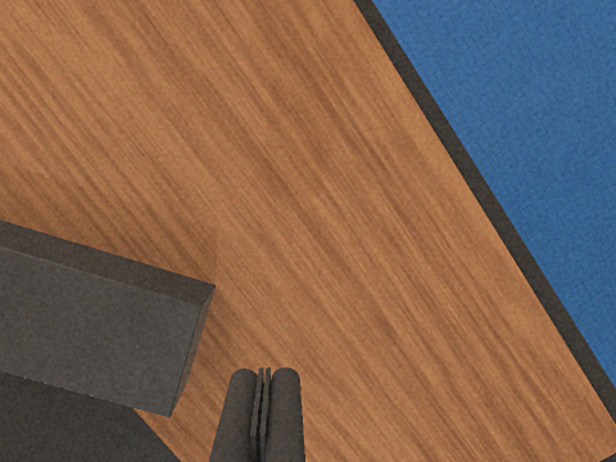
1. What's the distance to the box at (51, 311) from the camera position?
Roughly 171 mm
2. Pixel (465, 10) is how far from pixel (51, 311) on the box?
Roughly 1007 mm
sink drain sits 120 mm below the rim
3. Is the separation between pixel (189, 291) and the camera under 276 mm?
Yes
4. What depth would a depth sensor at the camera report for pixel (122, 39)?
Roughly 180 mm
